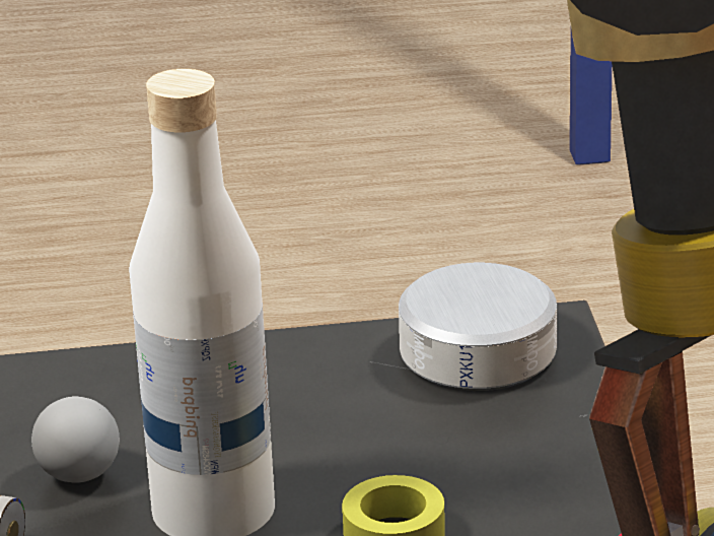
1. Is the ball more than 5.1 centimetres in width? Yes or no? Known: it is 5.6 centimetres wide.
yes
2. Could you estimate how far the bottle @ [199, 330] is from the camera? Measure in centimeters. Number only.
158
